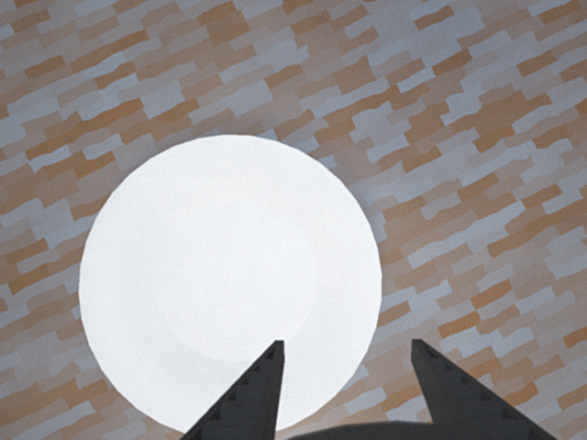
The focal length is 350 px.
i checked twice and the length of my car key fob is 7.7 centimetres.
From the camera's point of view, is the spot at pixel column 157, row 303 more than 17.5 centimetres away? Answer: Yes
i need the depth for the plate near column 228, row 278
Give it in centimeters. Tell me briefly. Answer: About 25.8 centimetres.
